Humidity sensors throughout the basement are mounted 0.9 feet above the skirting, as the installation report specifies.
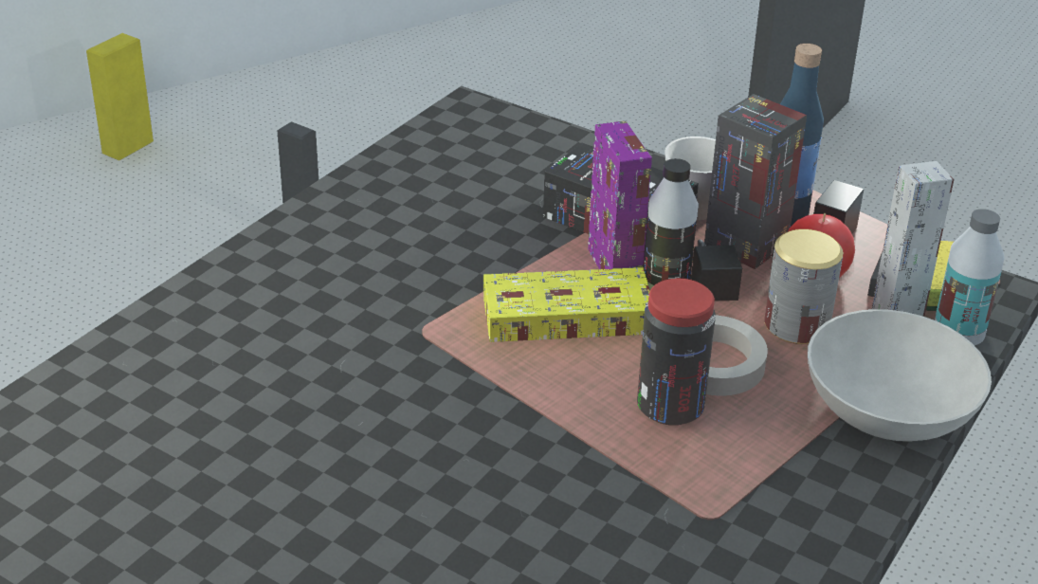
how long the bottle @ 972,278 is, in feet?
approximately 0.5 feet
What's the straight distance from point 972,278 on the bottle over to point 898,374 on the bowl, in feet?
approximately 0.4 feet
